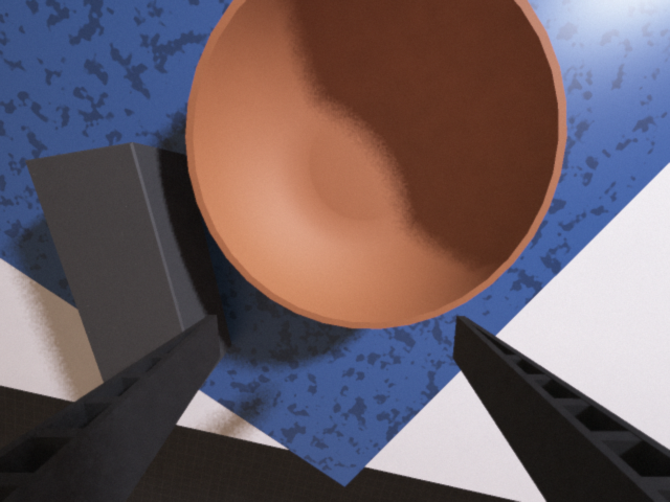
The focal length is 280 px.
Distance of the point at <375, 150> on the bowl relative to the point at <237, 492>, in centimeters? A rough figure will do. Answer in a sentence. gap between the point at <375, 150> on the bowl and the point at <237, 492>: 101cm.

The segment joining the point at <375, 150> on the bowl and the point at <237, 492> has a length of 101cm.

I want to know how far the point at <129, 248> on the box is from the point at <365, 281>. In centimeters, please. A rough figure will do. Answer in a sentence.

The Euclidean distance from the point at <129, 248> on the box to the point at <365, 281> measures 9cm.

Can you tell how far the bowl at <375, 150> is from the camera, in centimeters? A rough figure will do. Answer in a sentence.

The camera is separated from the bowl at <375, 150> by 12cm.

